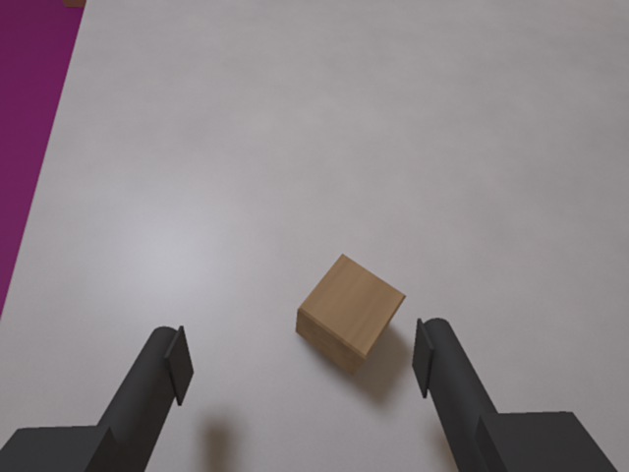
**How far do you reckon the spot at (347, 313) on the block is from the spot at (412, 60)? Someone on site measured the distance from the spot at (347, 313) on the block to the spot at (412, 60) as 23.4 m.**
It looks closer to 23.4cm, so I'd double-check that 23.4 m.

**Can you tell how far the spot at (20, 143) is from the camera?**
Close to 142.1cm.

